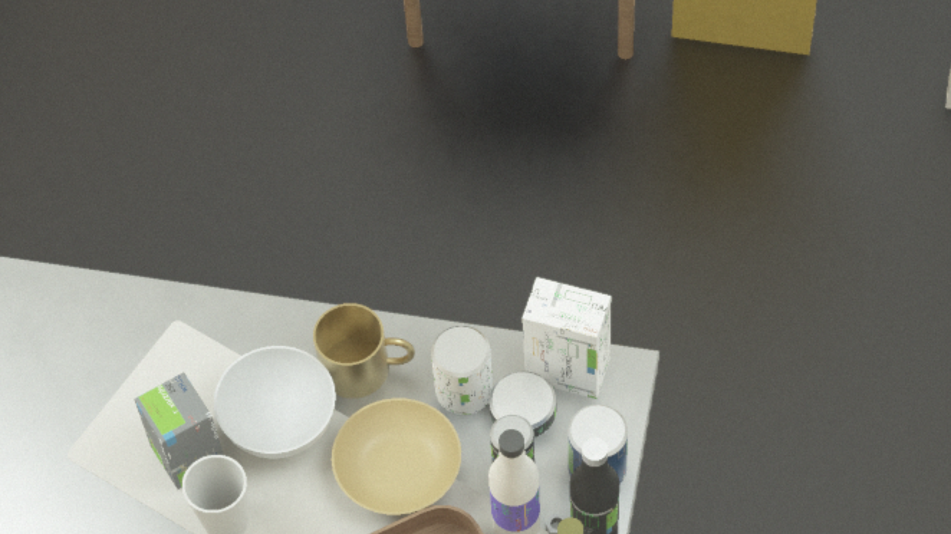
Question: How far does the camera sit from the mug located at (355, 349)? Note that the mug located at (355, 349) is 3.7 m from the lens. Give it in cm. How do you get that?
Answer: Distance from the camera = 370.0 cm (given)
There's nothing to calculate: the depth is 370.0 cm.
